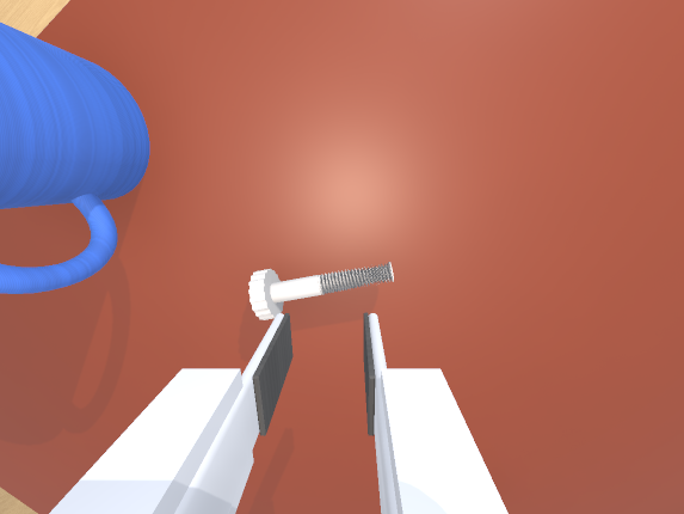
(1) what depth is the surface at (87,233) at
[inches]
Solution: 6.6 in
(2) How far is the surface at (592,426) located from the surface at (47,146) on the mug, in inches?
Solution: 13.7 in
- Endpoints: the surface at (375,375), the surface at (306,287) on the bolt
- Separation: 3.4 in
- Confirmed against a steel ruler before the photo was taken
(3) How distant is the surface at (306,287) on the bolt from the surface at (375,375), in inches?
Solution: 3.4 in
